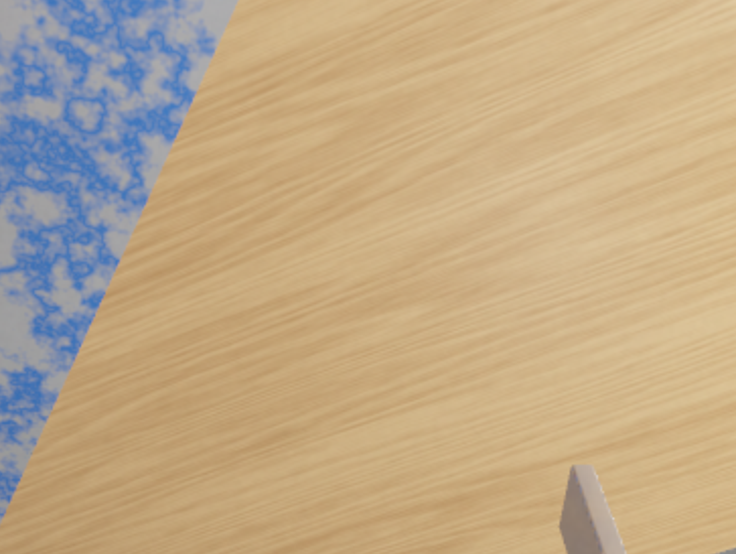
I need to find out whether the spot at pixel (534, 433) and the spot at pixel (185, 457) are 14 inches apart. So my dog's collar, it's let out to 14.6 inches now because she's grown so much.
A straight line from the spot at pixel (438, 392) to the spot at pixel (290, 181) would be 4.4 inches long.
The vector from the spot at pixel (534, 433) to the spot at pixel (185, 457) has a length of 5.8 inches.
